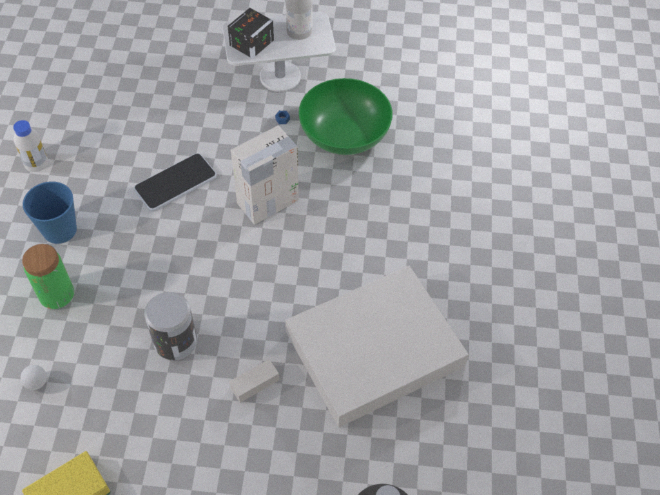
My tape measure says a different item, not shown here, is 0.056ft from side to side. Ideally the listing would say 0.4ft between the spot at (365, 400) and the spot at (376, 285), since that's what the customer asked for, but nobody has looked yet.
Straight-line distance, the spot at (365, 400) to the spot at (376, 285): 0.7ft.
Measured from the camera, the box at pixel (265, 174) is 5.2ft away.
